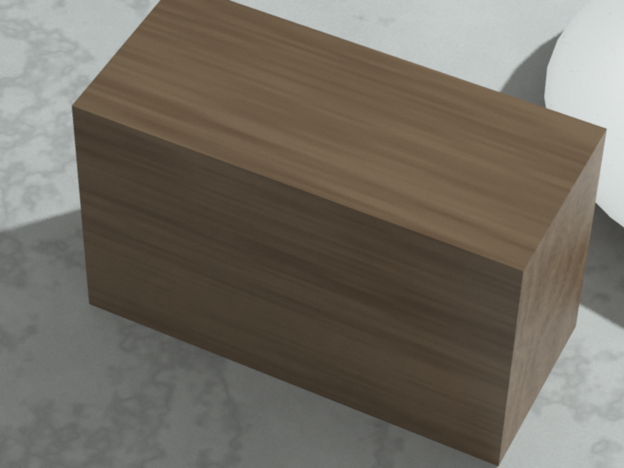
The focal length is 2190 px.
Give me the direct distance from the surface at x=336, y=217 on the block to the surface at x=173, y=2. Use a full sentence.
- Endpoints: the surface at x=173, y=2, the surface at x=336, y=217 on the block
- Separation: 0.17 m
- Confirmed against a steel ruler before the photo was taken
A string stretched from the surface at x=336, y=217 on the block to the surface at x=173, y=2 would measure 0.17 m.
